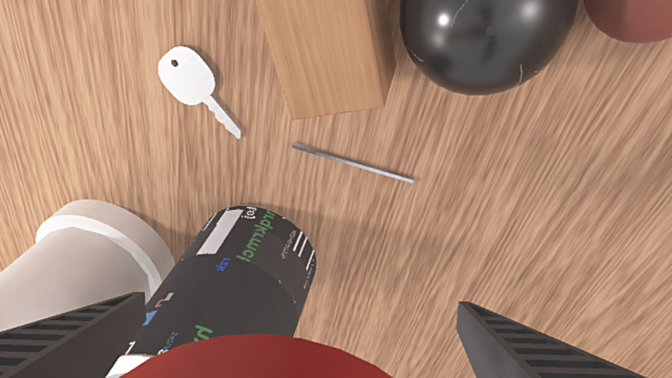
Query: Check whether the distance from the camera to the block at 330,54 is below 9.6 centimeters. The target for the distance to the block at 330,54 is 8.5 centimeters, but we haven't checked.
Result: no
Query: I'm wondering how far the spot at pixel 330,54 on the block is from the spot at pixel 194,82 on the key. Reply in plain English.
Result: About 9.6 centimeters, straight-line.
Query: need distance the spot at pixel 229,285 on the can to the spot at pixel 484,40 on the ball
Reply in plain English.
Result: About 14.6 centimeters, straight-line.
